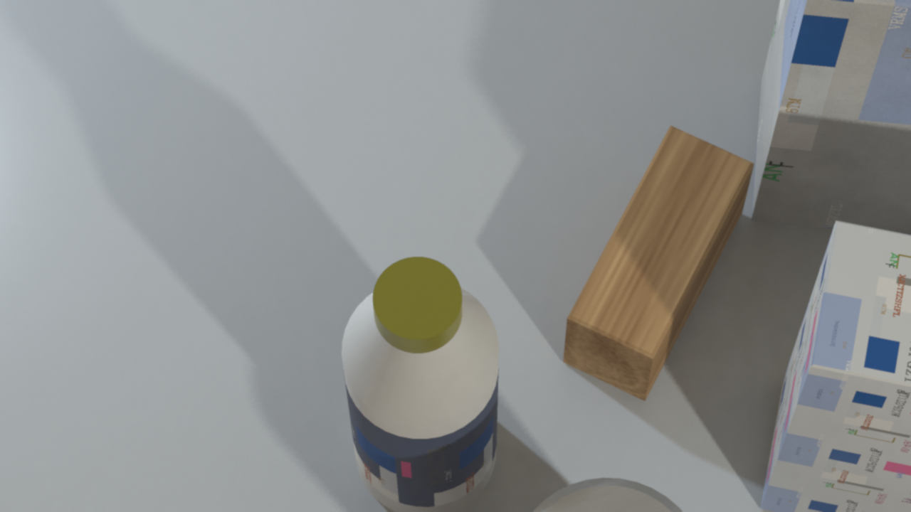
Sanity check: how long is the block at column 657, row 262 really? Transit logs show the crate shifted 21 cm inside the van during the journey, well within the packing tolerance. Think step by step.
Distance ≈ 98.9 cm
Endpoints: (596, 377), (716, 146)
Span in the image = √((716 - 596)² + (377 - 146)²) = 260 px
Focal length ≈ 2520 px
Real span = distance × span in the image / focal length = 98.9 × 260 / 2520 = 10.2 cm
